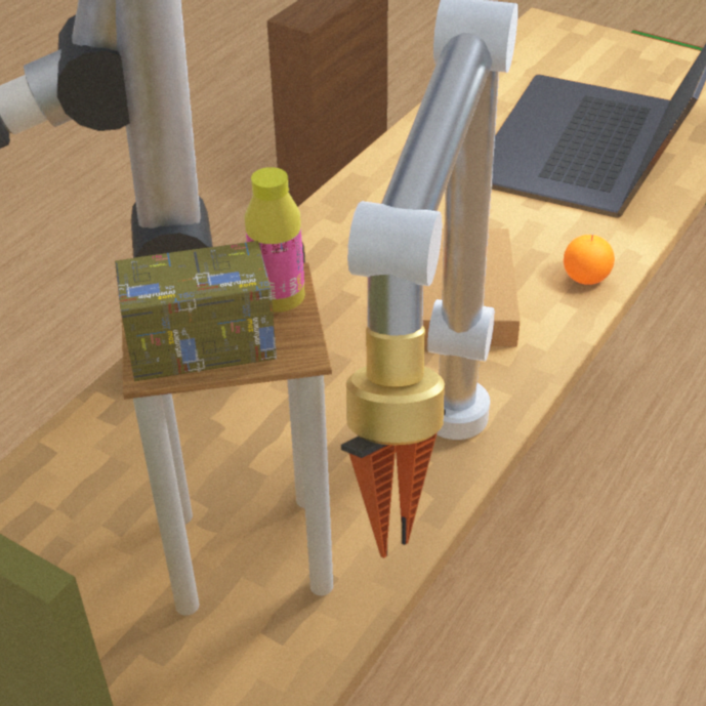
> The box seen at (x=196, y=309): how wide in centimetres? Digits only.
11.9
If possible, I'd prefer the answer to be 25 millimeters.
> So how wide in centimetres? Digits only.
11.9
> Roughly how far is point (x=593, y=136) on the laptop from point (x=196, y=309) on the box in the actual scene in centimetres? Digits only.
106.7
